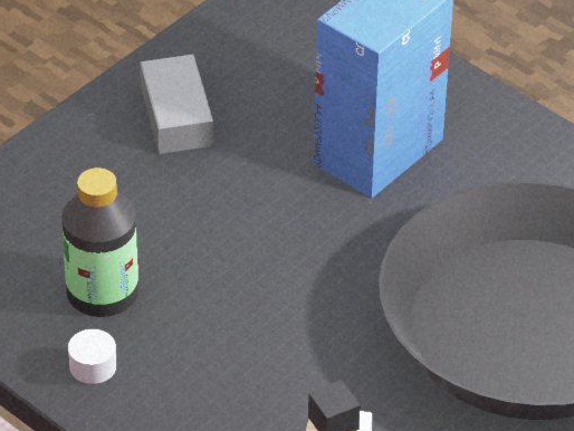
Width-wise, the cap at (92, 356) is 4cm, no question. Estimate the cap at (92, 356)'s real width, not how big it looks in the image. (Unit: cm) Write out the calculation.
True size = 4.0 cm (as stated)
Answer: 4.0 cm
